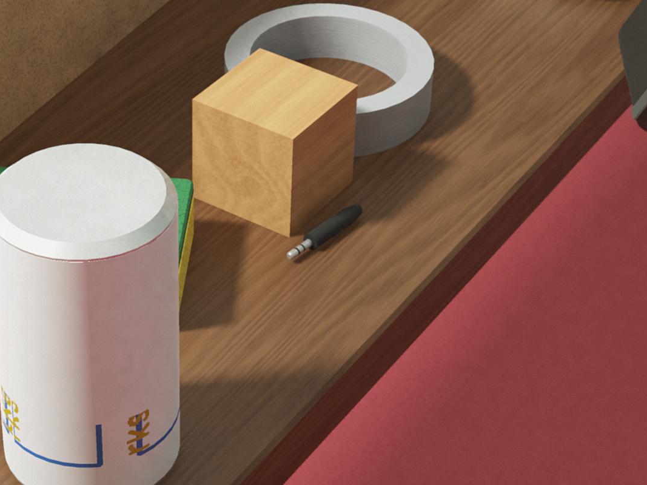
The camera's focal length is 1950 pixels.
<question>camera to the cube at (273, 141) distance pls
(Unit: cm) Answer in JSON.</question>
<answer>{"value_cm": 82.9}</answer>
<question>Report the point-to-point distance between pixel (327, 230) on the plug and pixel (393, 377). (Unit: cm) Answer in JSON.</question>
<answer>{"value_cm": 118.6}</answer>
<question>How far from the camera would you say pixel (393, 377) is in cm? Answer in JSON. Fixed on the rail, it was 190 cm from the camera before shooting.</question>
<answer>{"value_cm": 190}</answer>
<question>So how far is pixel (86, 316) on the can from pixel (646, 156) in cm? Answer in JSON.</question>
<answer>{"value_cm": 166.8}</answer>
